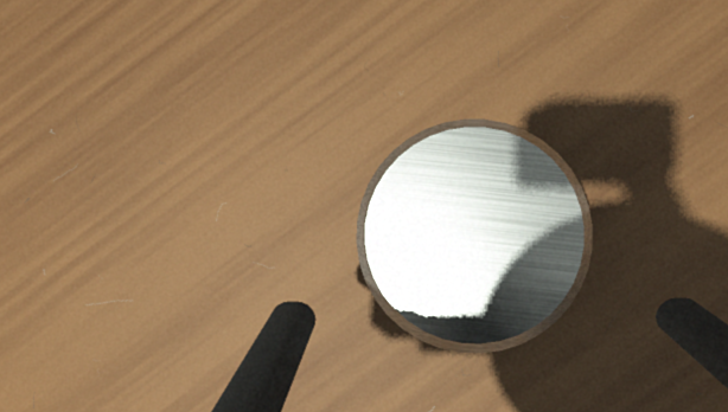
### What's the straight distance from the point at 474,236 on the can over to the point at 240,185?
11 cm

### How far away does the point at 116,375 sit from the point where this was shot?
24 cm

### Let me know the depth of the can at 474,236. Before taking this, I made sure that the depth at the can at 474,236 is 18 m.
That 18 m doesn't fit this picture. I'd estimate 18 cm.

